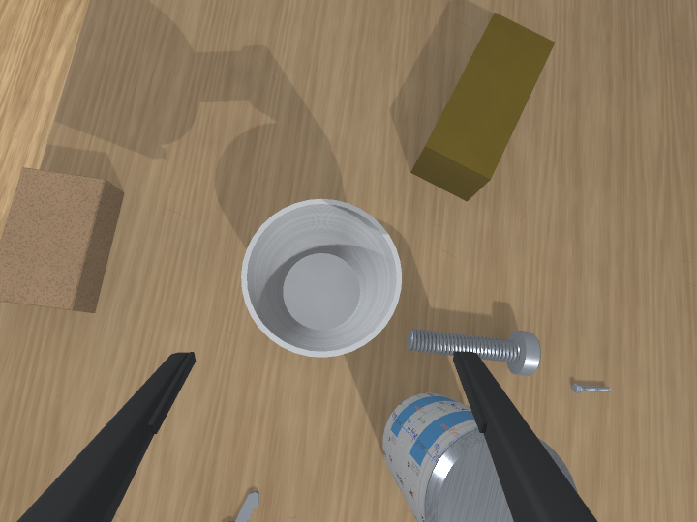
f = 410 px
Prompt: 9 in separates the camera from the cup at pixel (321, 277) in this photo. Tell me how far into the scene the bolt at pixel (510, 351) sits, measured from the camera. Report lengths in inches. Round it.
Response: 8 in.

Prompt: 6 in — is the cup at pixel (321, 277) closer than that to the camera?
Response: No

